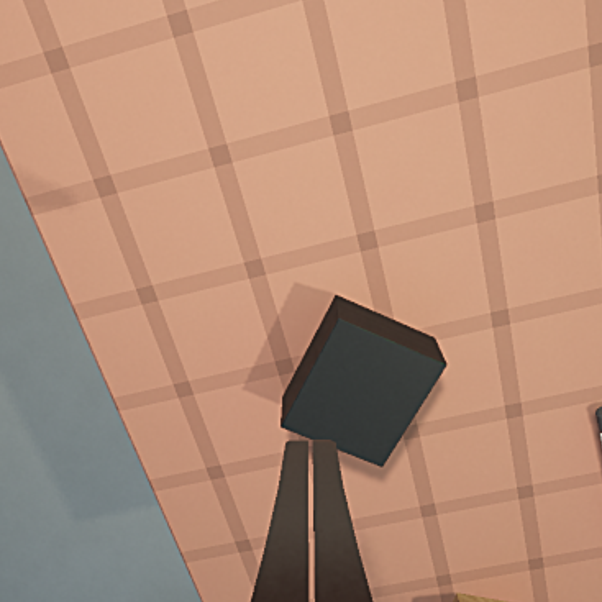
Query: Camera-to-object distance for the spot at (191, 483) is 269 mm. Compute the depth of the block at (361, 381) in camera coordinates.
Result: Approximately 221 mm.
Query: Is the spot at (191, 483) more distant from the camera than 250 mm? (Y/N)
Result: Y.
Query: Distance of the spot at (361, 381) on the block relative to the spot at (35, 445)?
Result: Approximately 1070 mm.
